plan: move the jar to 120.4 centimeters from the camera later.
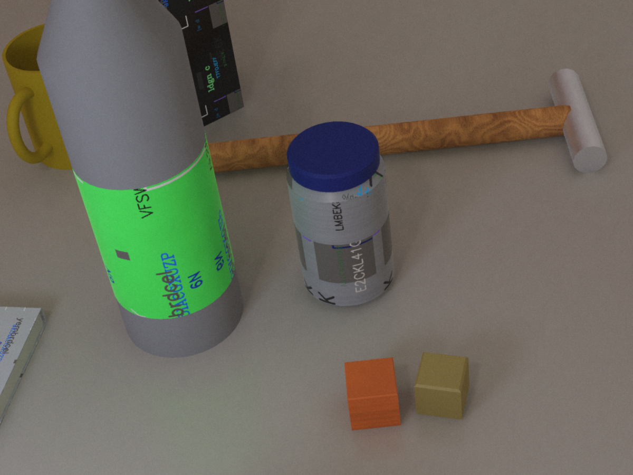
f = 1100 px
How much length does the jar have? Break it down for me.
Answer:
Depth ≈ 77.2 cm
Endpoints: (330, 122), (348, 305)
Apparent size = √((348 - 330)² + (305 - 122)²) = 184 px
Real size = depth · apparent size / focal length = 77.2 · 184 / 1100 = 12.9 cm
